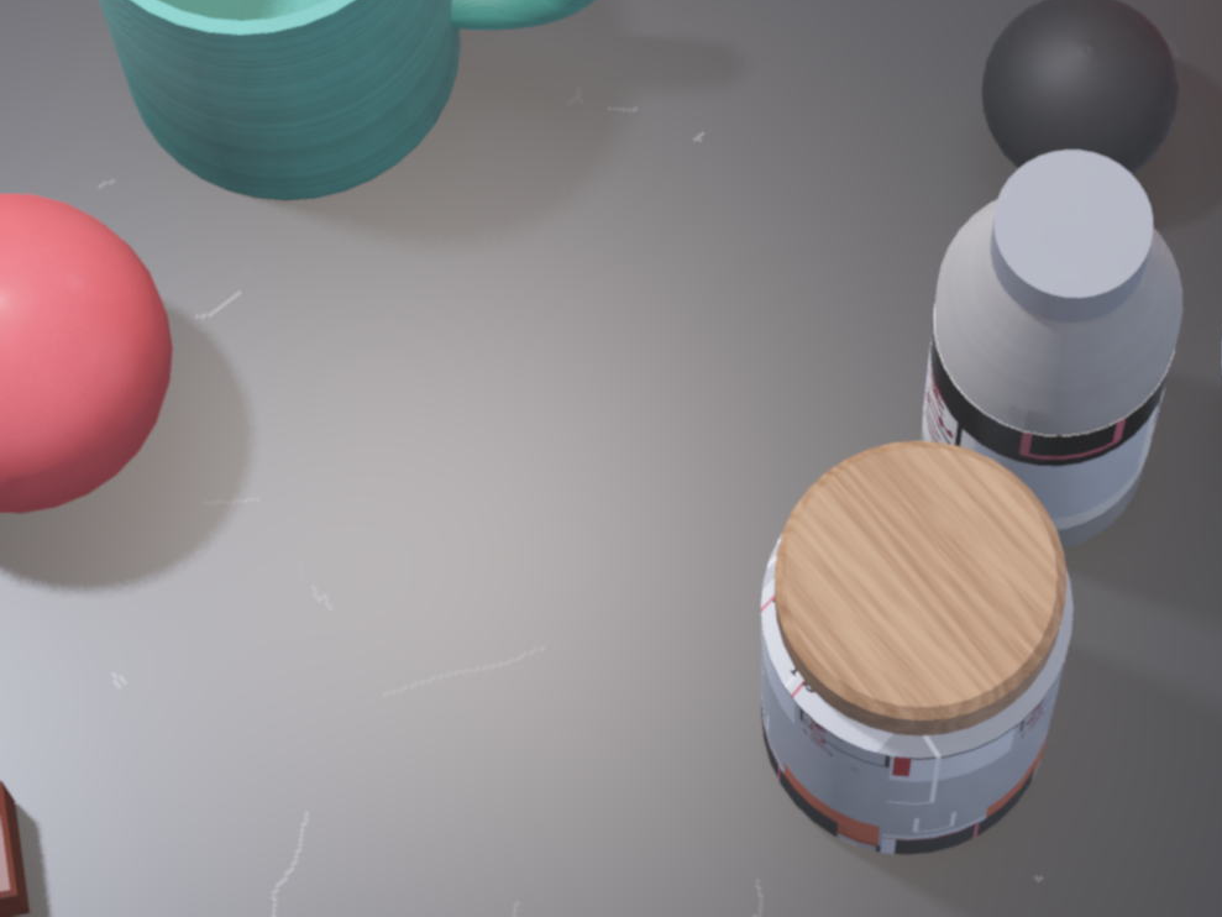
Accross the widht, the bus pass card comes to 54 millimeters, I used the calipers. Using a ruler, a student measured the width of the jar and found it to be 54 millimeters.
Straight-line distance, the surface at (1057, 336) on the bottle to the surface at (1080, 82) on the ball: 97 millimeters.
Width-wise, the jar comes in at 54 millimeters.
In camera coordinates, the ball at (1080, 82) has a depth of 821 millimeters.
